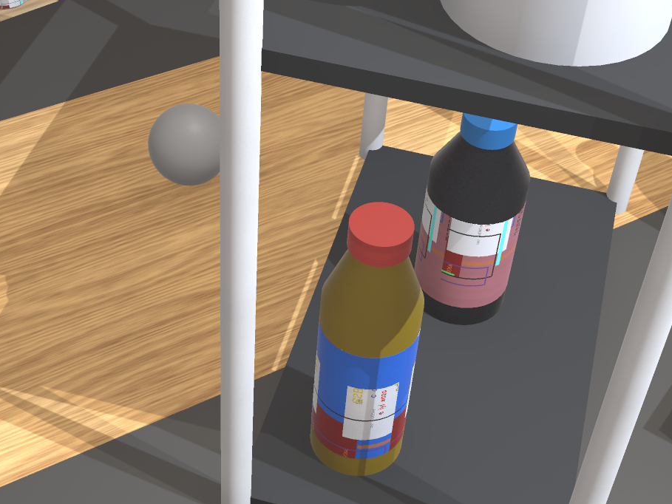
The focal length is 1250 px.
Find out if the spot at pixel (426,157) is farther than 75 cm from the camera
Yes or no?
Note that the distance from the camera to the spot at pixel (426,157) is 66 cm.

No.

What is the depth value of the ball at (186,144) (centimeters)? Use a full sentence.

The z-distance from the camera to the ball at (186,144) is 61 cm.

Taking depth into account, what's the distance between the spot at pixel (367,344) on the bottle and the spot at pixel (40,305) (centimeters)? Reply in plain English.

Straight-line distance, the spot at pixel (367,344) on the bottle to the spot at pixel (40,305): 19 cm.

